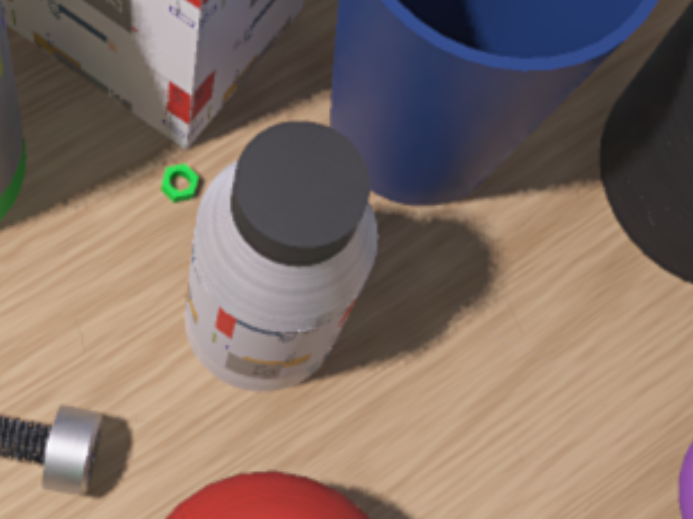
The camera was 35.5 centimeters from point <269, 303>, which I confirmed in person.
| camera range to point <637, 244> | 46.5 centimeters |
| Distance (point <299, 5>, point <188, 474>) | 16.2 centimeters |
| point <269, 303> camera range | 35.5 centimeters |
